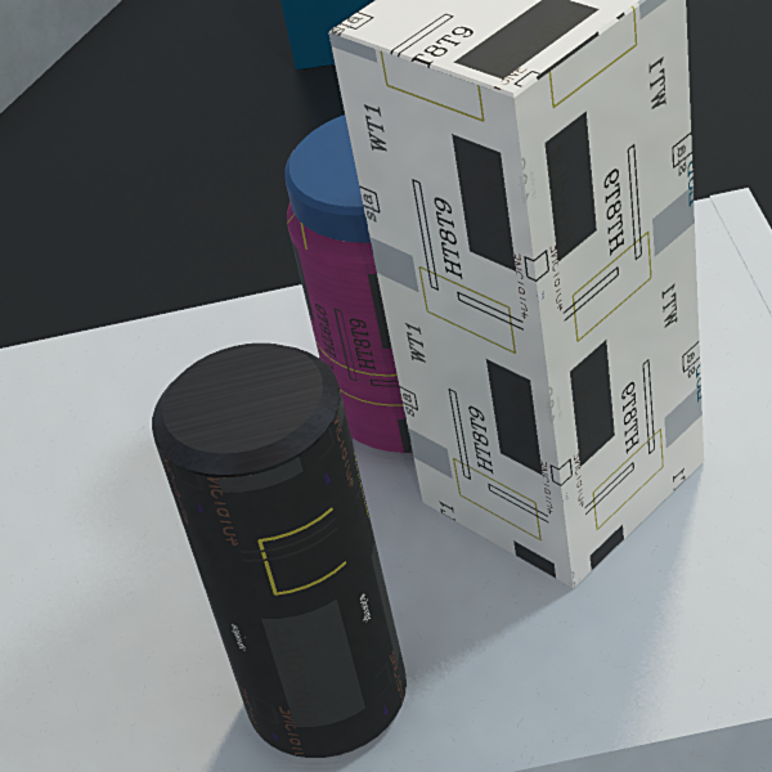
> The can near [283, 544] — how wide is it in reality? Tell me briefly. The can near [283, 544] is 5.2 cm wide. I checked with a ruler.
5.2 cm
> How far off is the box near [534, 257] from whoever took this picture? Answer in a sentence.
The camera is 46.9 cm from the box near [534, 257].
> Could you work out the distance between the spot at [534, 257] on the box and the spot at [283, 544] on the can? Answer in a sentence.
It comes to 10.7 cm.
